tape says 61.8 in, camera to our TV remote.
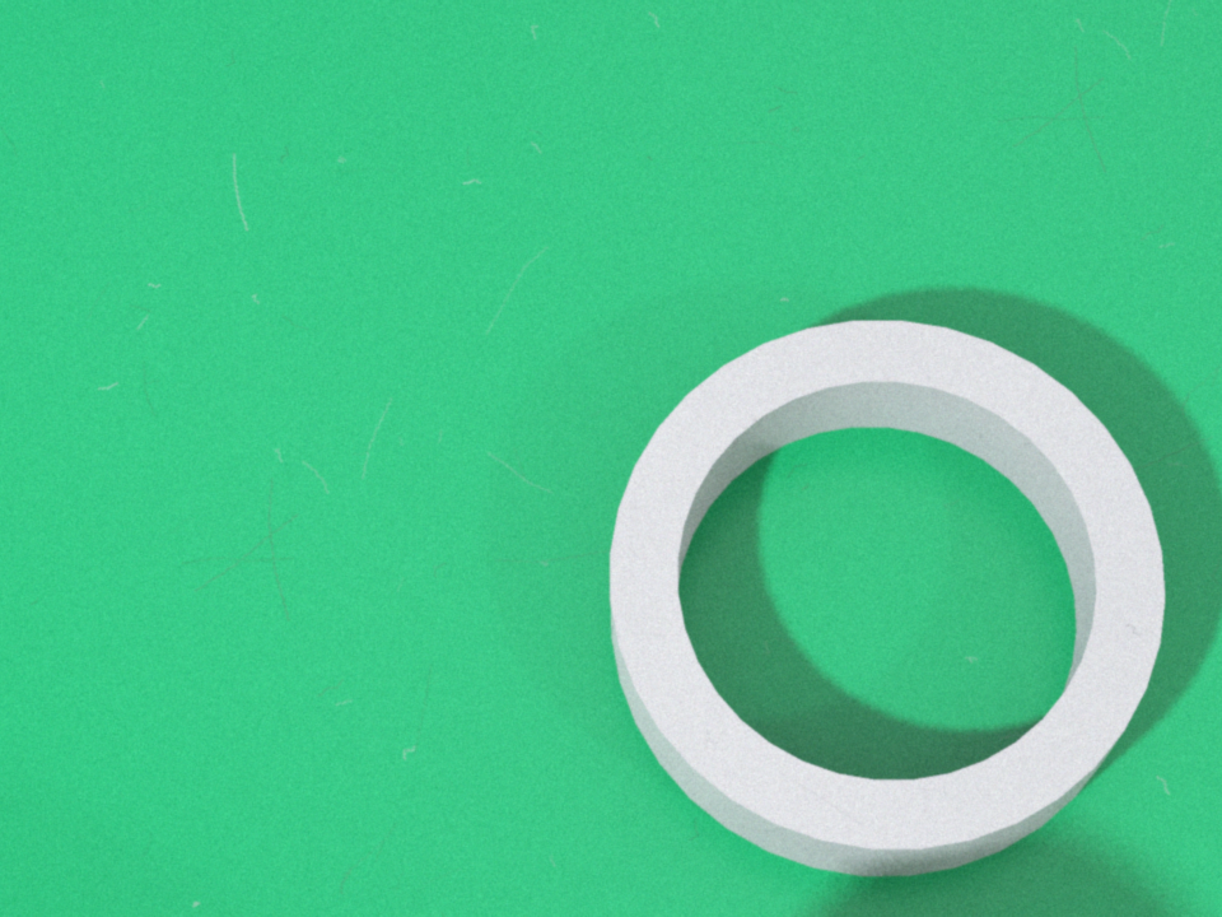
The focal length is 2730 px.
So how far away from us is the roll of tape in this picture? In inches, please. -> 20.2
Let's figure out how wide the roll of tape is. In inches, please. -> 3.9
